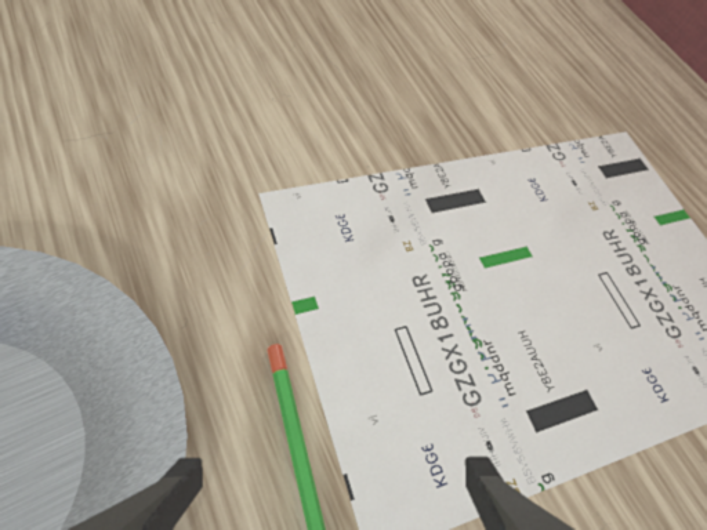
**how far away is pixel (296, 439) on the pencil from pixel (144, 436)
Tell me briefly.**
Just about 6.8 centimeters.

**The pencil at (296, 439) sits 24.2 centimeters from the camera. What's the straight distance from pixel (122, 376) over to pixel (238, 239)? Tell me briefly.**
Straight line: 10.2 centimeters.

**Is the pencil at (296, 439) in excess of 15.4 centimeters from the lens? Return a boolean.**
true

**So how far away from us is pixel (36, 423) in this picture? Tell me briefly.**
23.1 centimeters from the camera.

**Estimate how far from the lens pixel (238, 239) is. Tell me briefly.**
30.1 centimeters.

